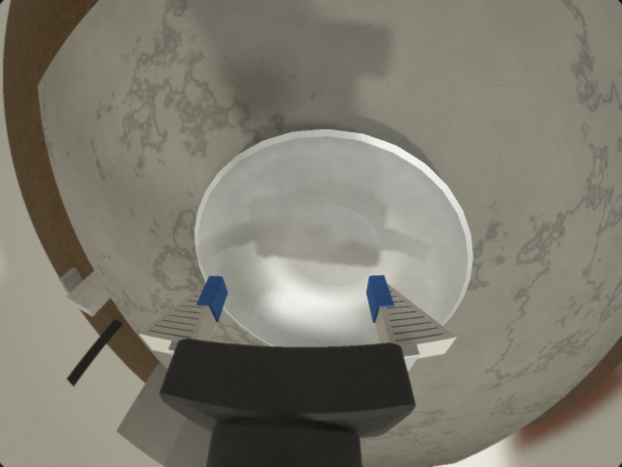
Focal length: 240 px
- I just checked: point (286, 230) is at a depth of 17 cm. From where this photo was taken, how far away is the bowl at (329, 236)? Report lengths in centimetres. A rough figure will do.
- 17 cm
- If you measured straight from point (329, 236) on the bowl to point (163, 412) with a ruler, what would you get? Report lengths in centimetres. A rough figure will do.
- 116 cm
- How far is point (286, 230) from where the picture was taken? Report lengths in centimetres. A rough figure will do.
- 17 cm
